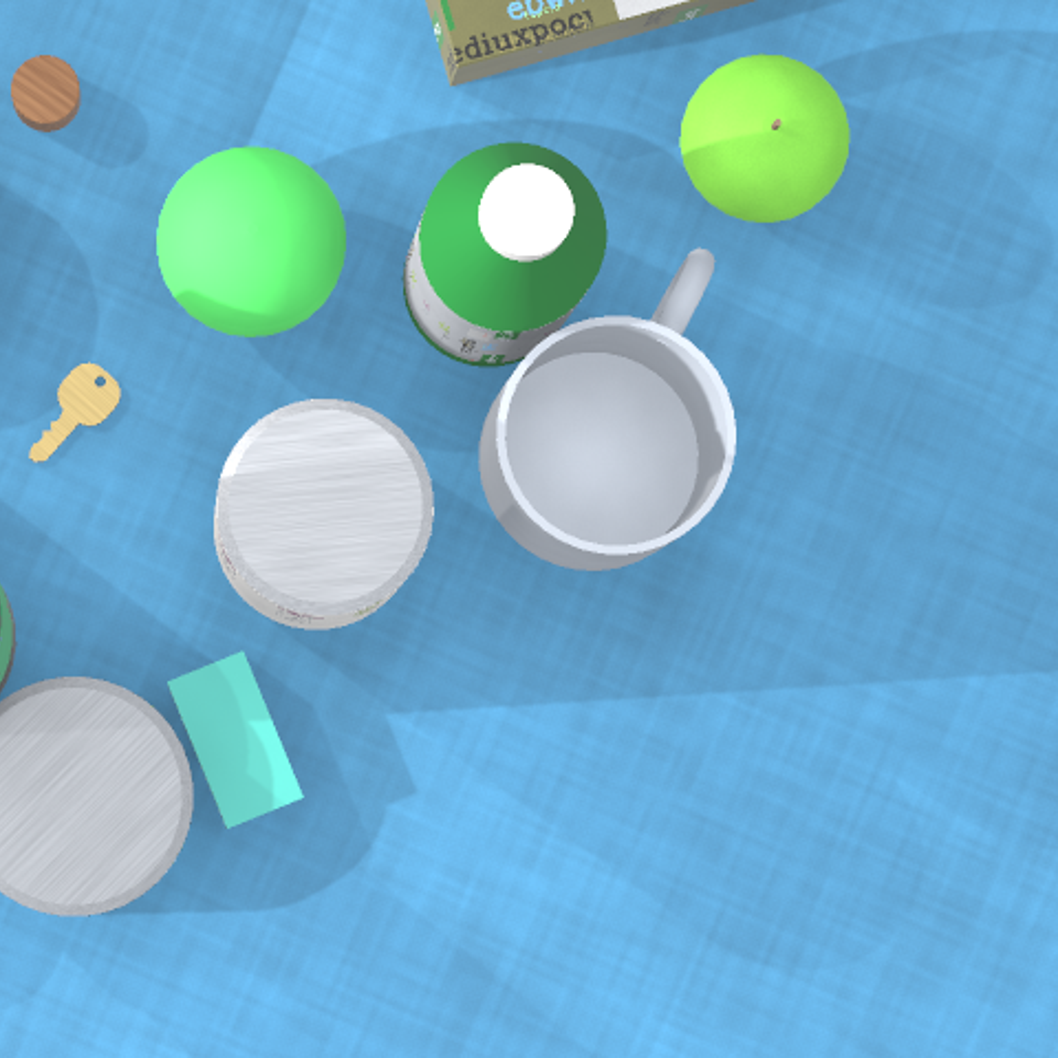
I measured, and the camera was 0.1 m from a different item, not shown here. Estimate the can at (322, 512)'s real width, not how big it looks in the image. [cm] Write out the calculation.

Distance ~ 158.8 cm
Endpoints: (214, 514), (433, 514)
Span in pixels = 433 - 214 = 219 px
Focal length ~ 4680 px
Physical span = distance * span in pixels / focal length = 158.8 * 219 / 4680 = 7.4 cm
